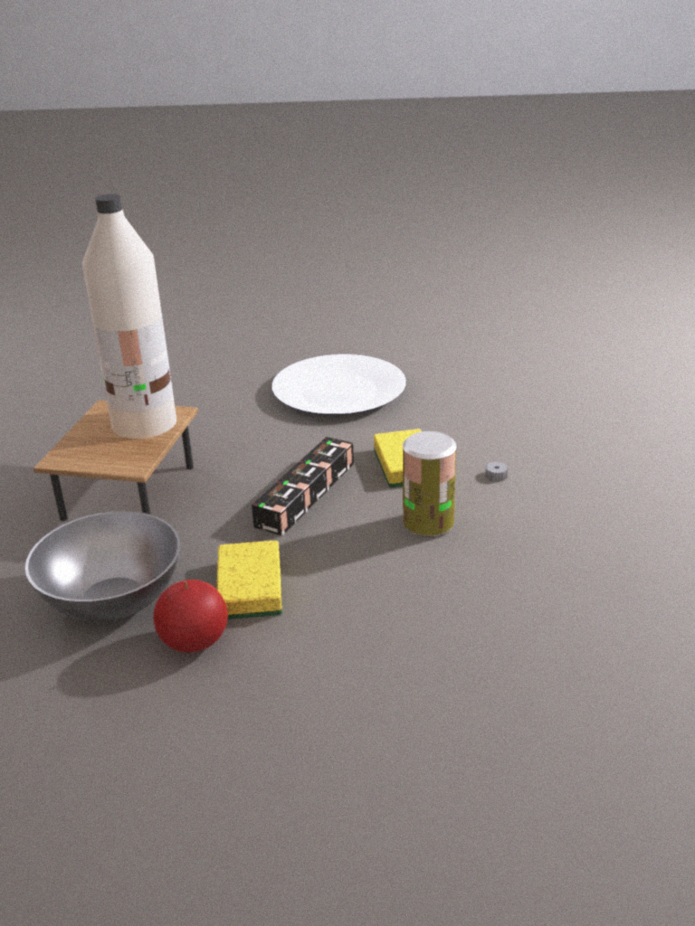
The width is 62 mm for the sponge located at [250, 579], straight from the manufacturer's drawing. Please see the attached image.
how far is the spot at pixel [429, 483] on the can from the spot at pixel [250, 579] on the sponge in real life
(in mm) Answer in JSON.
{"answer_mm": 213}

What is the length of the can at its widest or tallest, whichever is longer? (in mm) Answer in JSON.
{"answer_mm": 114}

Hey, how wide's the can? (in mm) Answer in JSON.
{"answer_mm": 55}

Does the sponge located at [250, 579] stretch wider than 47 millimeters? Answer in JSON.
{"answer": true}

